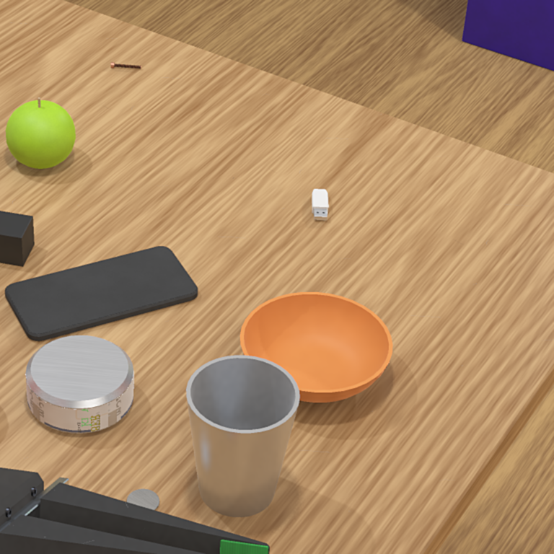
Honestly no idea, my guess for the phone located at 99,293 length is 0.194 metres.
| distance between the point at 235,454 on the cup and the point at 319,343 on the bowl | 0.227 metres |
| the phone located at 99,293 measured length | 0.156 metres |
